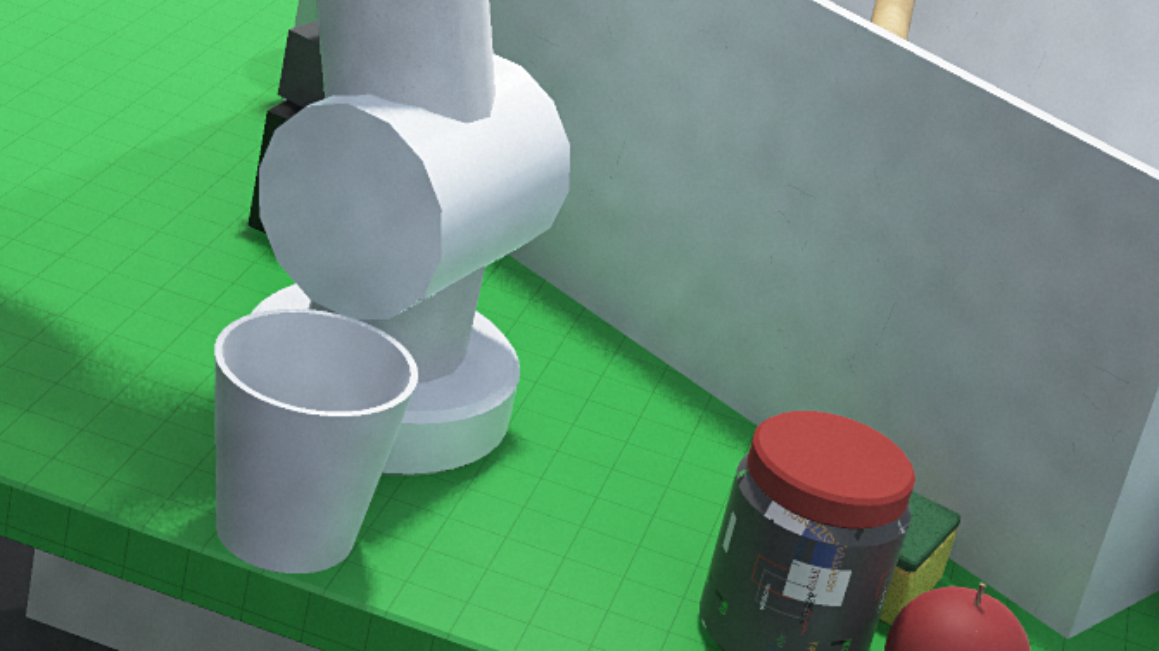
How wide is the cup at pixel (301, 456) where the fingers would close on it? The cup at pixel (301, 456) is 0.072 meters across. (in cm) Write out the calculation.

True span = 7.2 cm (from the question)
There's nothing to calculate: the width is 7.2 cm.
